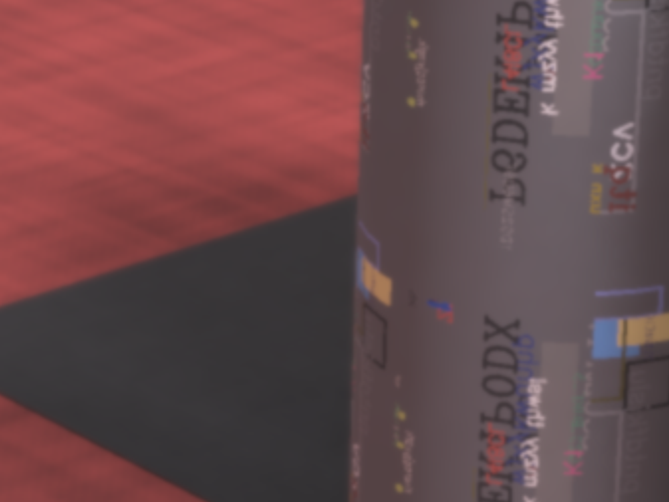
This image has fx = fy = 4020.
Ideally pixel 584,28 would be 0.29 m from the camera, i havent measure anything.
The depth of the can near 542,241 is 0.5 m.
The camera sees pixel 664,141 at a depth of 0.5 m.
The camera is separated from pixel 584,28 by 0.49 m.
